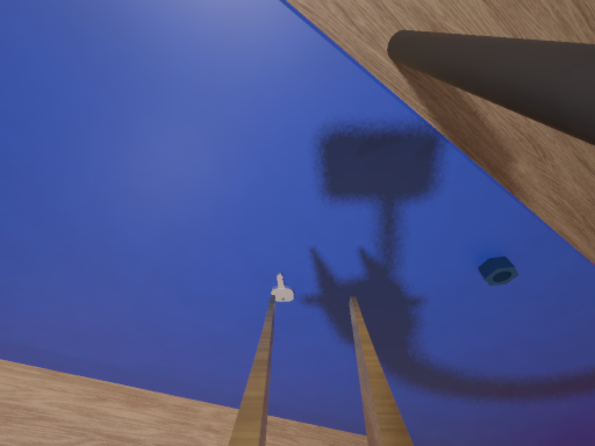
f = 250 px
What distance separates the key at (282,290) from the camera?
27.5 cm.
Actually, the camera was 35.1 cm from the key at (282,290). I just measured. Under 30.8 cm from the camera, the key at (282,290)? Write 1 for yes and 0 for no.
0
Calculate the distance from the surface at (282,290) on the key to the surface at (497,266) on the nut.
26.7 cm.
